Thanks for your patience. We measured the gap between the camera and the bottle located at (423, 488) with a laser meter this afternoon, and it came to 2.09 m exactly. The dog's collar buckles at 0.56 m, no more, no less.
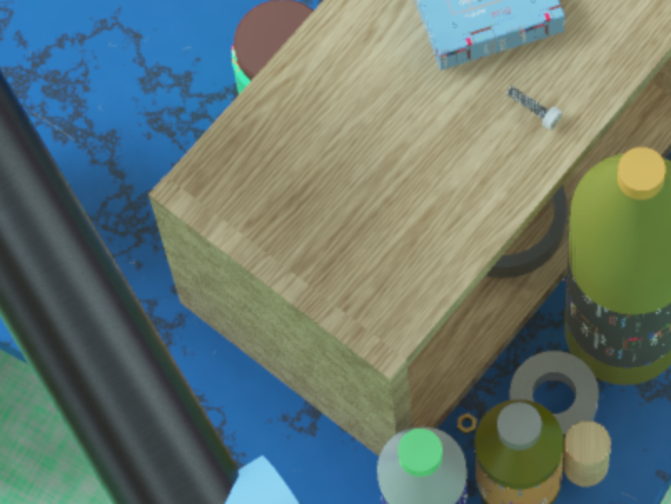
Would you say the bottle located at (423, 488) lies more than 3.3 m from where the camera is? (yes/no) No.
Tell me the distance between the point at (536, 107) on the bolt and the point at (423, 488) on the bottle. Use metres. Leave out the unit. 0.27
